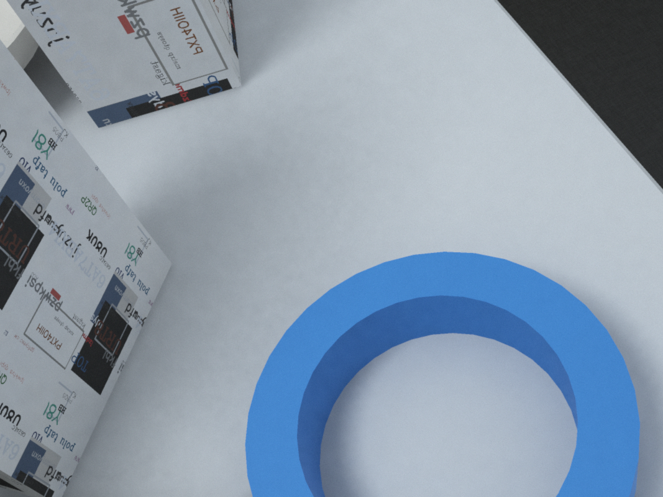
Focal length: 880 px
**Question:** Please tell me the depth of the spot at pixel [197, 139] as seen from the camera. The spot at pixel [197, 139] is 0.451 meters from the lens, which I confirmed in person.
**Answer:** 0.451 meters

